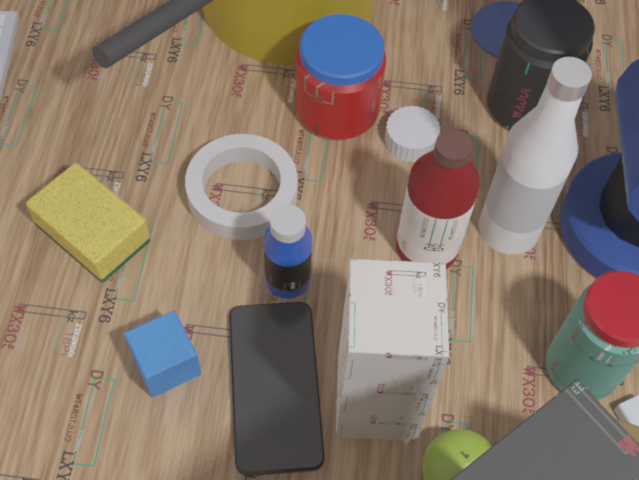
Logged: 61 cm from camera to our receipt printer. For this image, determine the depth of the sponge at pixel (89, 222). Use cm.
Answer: 84.8 cm
